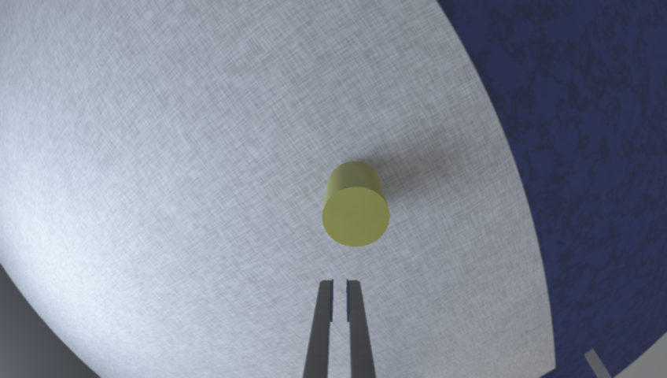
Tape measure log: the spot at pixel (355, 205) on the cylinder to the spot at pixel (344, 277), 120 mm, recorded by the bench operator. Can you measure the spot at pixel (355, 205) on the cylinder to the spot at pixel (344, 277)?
120 mm
